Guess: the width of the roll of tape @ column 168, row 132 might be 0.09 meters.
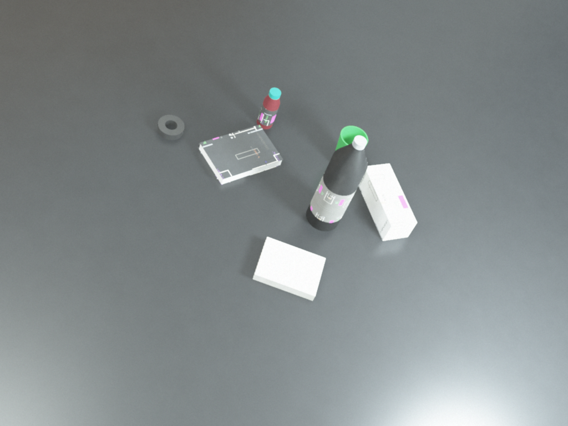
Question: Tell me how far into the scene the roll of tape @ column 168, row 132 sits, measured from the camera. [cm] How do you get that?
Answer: Real span ~ 6.8 cm
Edges: (157, 124), (183, 130)
Span in the image = sqrt((183 - 157)**2 + (130 - 124)**2) = 27 px
Focal length ~ 890 px
Distance = focal length * real span / span in the image = 890 * 6.8 / 27 = 224.1 cm
